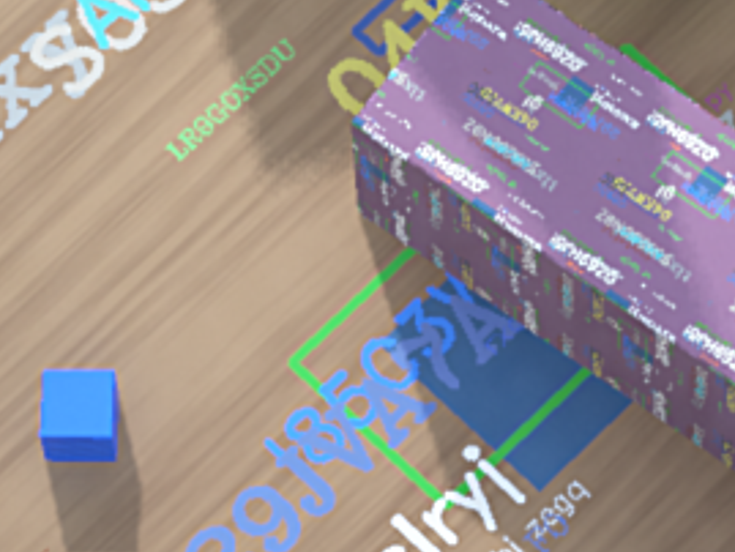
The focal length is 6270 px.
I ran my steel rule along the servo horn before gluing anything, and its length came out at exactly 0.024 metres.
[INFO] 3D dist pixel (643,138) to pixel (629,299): 0.05 metres
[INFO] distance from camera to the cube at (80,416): 1.95 metres
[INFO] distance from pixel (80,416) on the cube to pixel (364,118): 0.13 metres
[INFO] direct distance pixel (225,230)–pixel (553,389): 0.12 metres
